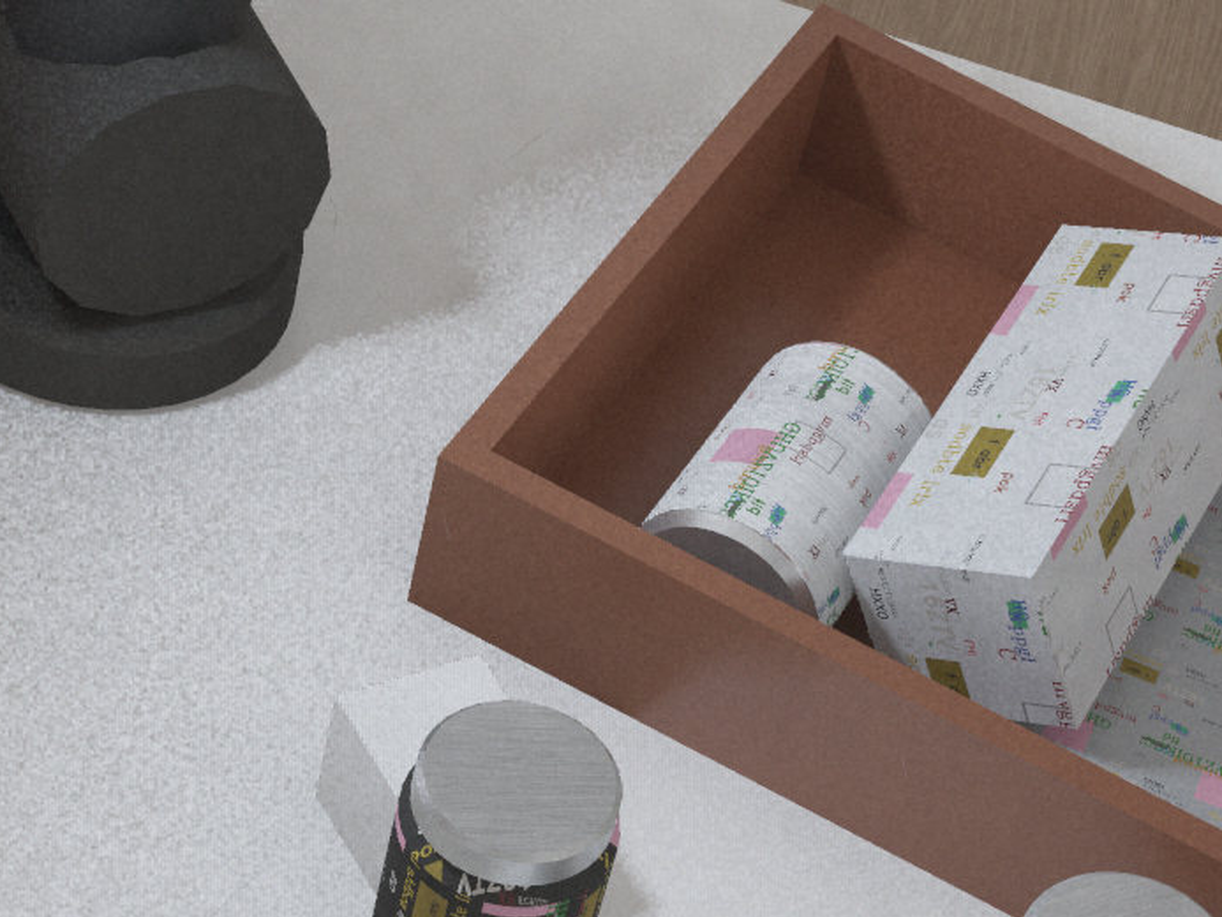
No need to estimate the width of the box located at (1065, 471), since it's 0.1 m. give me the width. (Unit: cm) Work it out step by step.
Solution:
True span: about 10.0 cm (as stated)
So the width is 10.0 cm.
